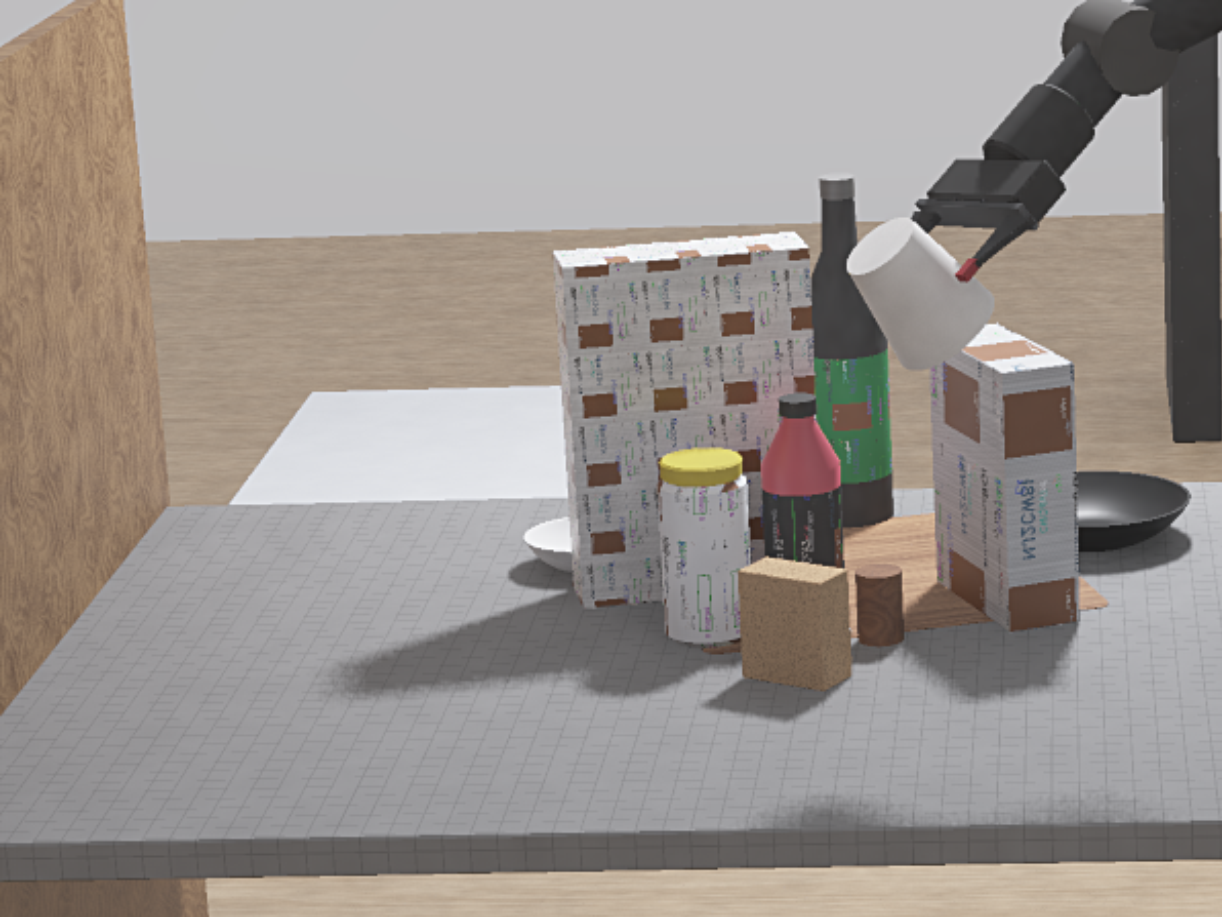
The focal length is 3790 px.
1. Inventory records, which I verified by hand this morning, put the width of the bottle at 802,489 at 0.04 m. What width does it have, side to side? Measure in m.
0.04 m
